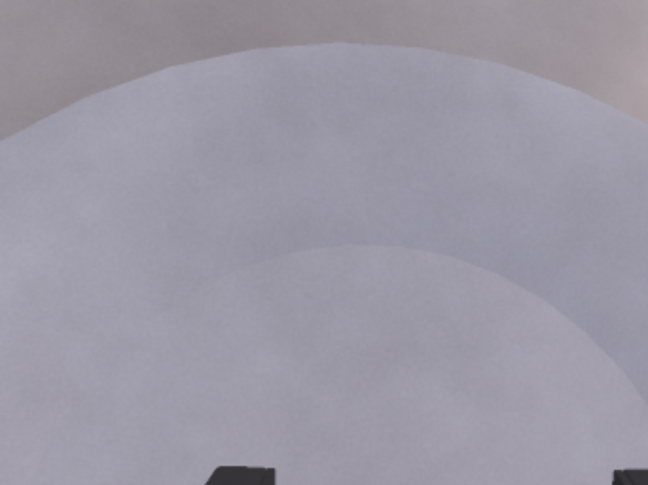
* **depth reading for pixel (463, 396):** 0.133 meters
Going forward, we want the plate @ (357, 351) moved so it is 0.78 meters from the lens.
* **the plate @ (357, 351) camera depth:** 0.138 meters
